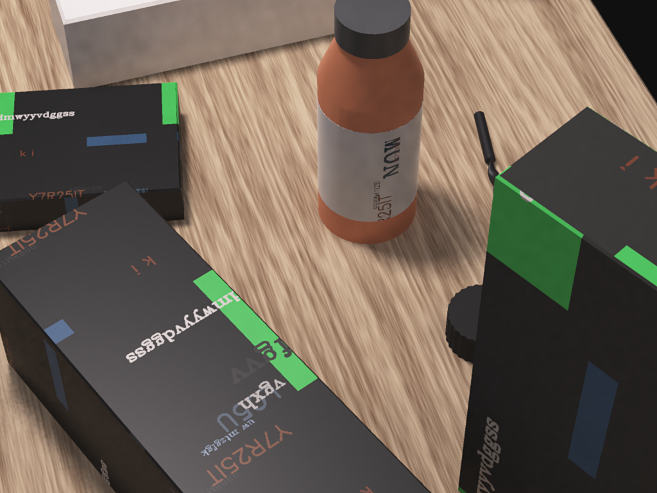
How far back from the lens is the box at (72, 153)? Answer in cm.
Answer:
69.2
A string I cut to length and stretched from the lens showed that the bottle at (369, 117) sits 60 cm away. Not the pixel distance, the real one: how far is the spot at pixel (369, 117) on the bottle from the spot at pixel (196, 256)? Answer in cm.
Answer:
8.8
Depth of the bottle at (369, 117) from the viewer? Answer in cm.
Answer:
60
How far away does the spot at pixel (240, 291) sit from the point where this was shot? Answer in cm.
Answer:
64.1
